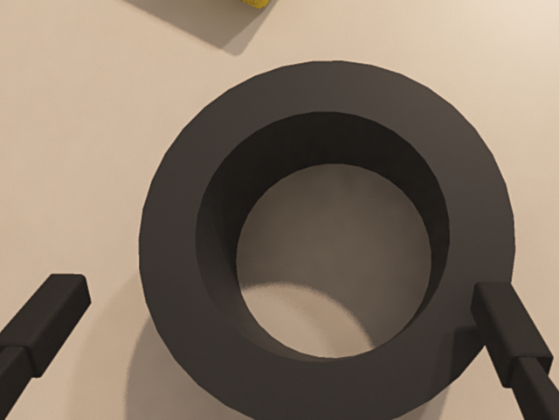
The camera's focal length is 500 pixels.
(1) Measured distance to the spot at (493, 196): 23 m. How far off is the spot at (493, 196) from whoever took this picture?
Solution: 23 m can't be right. It looks like about 0.142 m.
